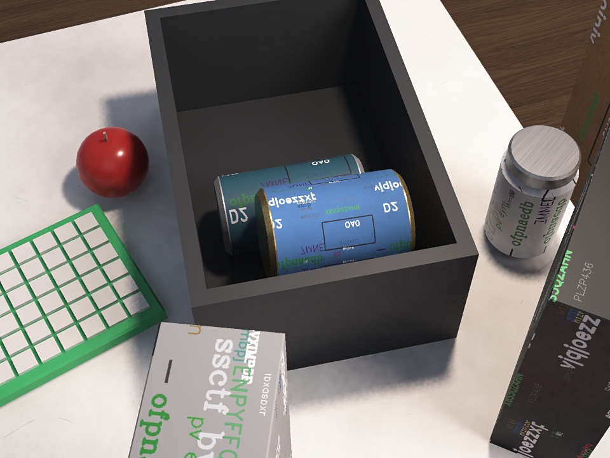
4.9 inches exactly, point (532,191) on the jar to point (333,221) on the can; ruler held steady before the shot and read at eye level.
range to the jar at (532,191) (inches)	20.9
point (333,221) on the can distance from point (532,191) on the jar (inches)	4.9
